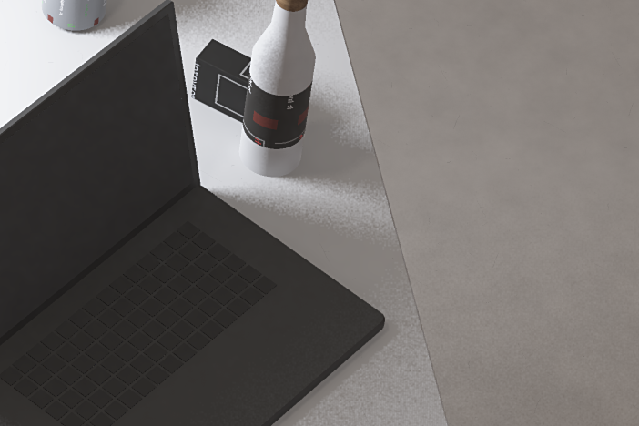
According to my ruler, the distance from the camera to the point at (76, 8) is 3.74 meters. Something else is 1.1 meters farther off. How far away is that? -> 4.84 meters.
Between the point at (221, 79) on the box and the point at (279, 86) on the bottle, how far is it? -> 0.11 meters.
